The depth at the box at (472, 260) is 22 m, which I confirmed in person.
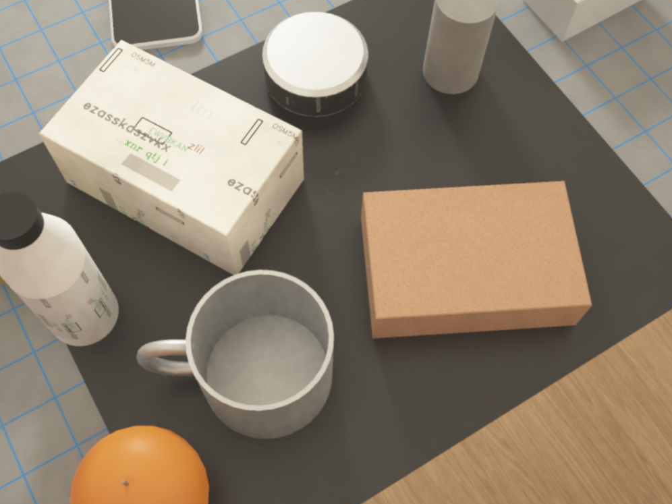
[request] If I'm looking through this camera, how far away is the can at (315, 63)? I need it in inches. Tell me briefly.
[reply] Maybe 25.1 inches.
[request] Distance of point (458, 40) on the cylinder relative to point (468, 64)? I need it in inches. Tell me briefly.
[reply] Estimated: 1.2 inches.
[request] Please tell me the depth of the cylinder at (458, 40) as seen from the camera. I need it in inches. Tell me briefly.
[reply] Somewhere near 24 inches.
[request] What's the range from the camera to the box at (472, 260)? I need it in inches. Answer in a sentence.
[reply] Roughly 22.1 inches. The 22 m figure must have the wrong number or unit.
